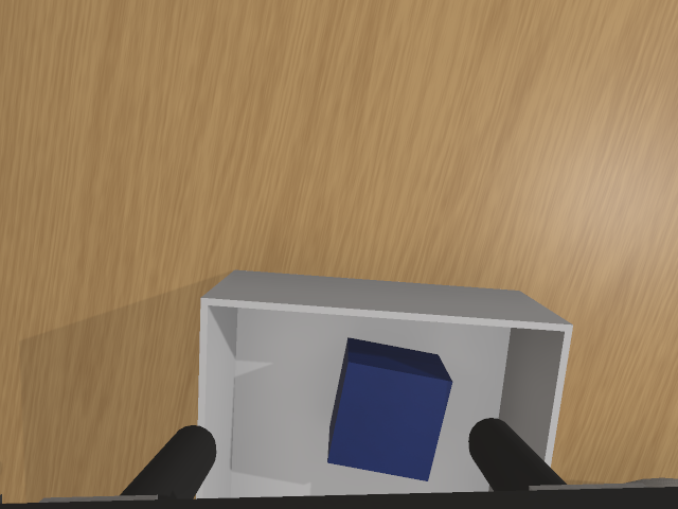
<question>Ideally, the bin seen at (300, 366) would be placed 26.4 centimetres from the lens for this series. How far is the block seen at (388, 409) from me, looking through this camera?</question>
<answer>Roughly 23 centimetres</answer>
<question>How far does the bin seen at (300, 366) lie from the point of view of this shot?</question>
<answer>Roughly 26.5 centimetres</answer>
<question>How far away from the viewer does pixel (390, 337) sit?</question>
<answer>Roughly 26.2 centimetres</answer>
